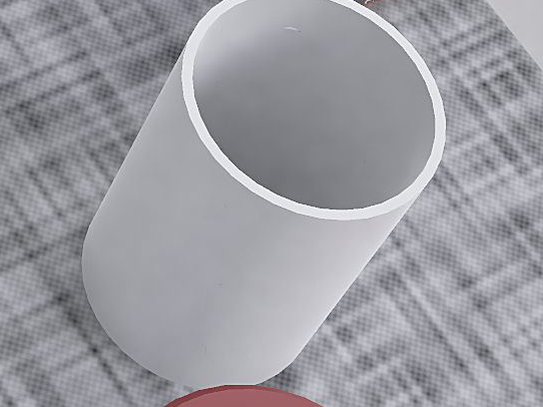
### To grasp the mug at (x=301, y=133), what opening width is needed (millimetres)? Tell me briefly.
72 millimeters

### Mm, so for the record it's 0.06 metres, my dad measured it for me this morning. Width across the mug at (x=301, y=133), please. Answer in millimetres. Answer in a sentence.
It's 60 millimeters.

